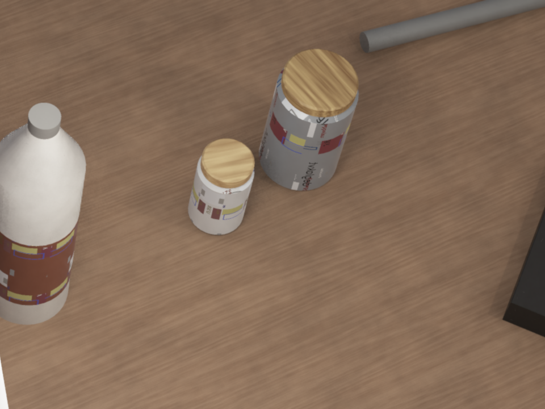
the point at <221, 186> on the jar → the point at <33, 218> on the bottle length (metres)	0.26
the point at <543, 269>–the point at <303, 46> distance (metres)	0.39
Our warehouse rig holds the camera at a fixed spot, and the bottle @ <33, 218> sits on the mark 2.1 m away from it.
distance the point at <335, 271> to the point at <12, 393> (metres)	0.39
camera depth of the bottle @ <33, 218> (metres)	2.1
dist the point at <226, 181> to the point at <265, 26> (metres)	0.33
